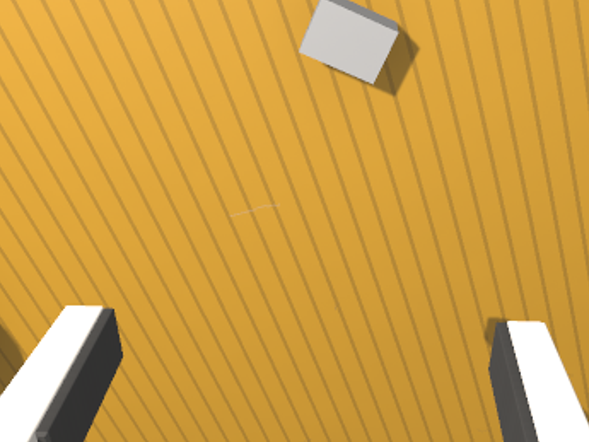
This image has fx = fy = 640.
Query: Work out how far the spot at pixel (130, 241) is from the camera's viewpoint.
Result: About 14.4 in
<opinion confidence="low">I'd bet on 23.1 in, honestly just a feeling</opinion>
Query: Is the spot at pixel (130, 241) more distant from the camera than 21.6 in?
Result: No
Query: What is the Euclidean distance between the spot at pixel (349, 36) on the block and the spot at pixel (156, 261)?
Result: About 6.8 in
